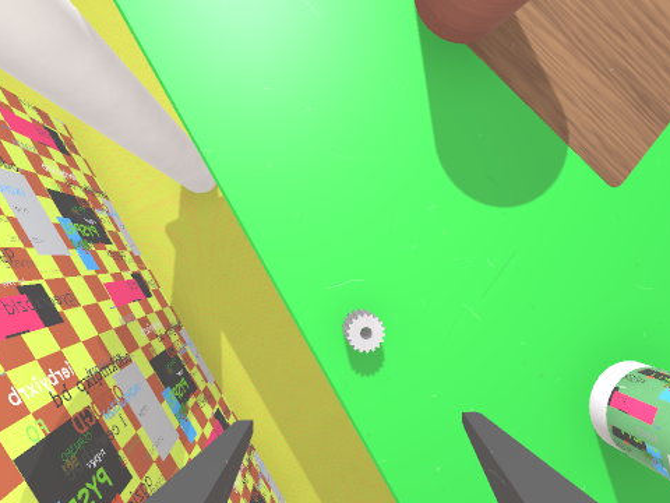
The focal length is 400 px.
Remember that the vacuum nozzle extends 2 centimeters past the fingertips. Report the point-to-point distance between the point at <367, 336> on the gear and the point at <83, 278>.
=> 66.1 centimeters.
